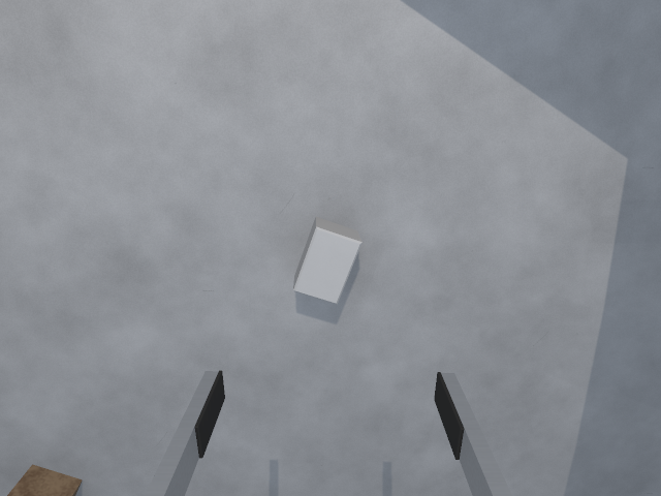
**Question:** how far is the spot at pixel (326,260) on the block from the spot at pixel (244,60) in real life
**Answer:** 0.124 m or so.

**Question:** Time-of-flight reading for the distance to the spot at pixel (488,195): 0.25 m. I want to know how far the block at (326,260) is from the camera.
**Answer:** The depth is 0.229 m.

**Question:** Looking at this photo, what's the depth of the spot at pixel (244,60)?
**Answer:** 0.217 m from the camera.

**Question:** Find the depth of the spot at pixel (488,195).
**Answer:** The answer is 0.25 m.

